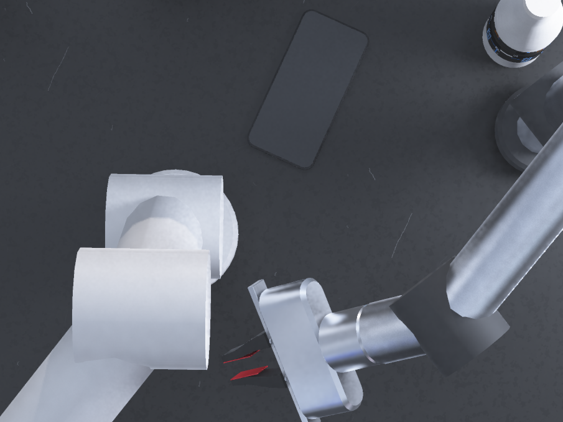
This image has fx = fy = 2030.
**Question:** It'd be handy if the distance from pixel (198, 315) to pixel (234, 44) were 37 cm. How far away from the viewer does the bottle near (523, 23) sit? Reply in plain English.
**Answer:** It's 177 cm away.

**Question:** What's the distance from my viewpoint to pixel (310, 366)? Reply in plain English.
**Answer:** I'd estimate 165 cm.

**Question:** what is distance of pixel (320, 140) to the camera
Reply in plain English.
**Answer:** That's 193 cm.

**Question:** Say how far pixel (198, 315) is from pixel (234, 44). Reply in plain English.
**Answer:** Somewhere around 52 cm.

